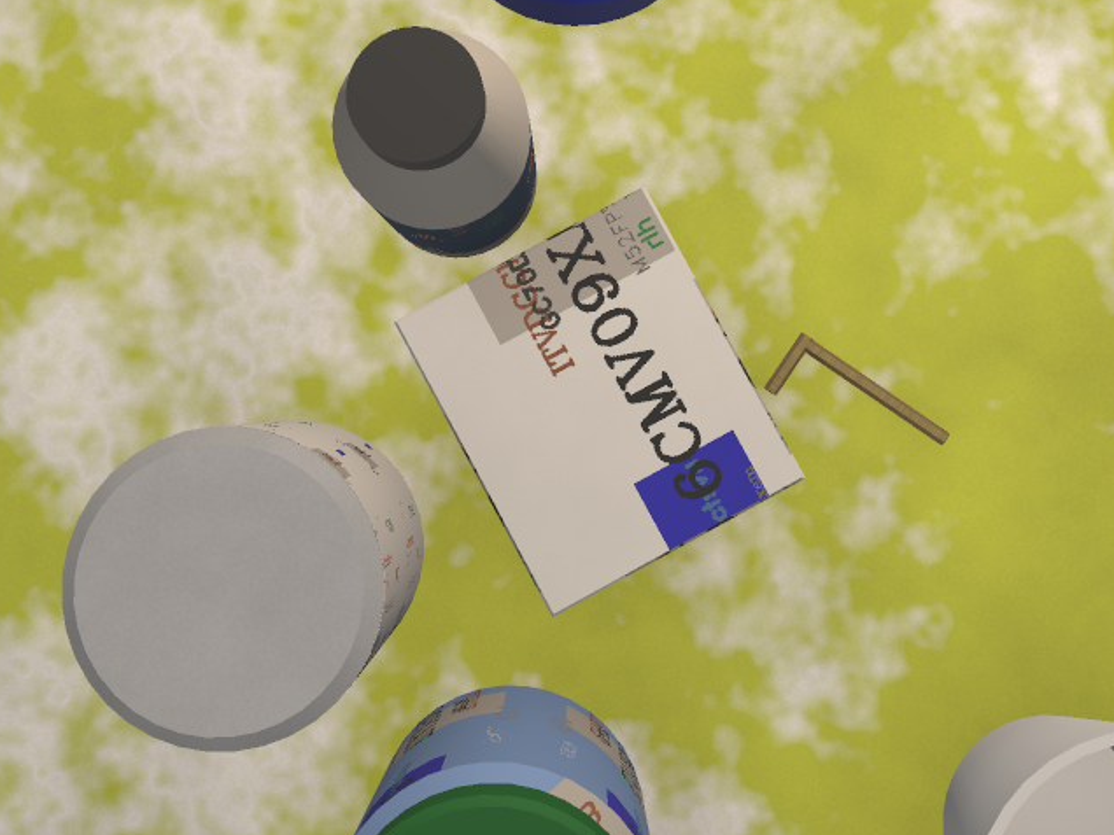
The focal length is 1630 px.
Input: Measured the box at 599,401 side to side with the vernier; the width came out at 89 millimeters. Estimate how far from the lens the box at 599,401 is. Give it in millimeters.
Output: 507
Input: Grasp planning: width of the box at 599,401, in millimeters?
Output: 89
